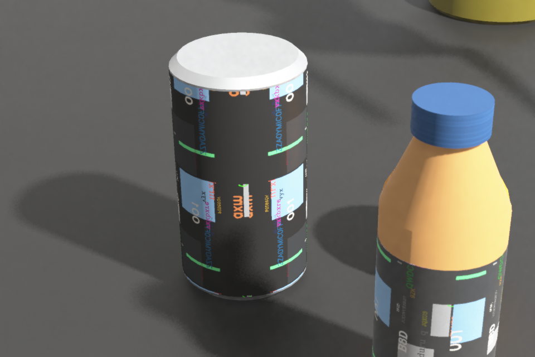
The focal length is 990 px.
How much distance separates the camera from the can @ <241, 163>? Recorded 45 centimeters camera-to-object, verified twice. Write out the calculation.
Distance ≈ 45.0 cm (from the question)
No estimate is needed, so the answer is 45.0 cm.
